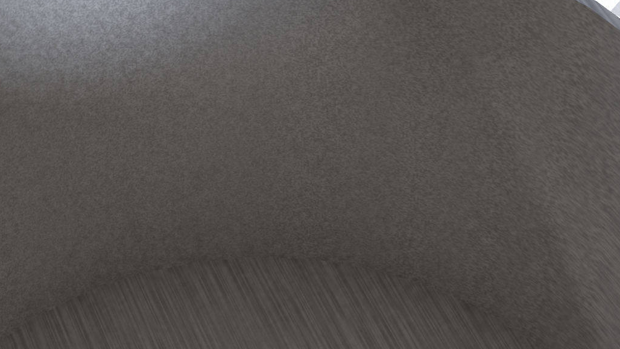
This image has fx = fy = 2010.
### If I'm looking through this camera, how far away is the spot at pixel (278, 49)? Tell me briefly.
Close to 50.3 centimetres.

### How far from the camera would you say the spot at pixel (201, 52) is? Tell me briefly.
Around 50.2 centimetres.

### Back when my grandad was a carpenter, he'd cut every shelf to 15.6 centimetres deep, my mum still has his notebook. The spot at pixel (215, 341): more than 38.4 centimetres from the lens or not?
yes

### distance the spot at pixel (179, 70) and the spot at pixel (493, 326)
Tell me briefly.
approx 10.9 centimetres

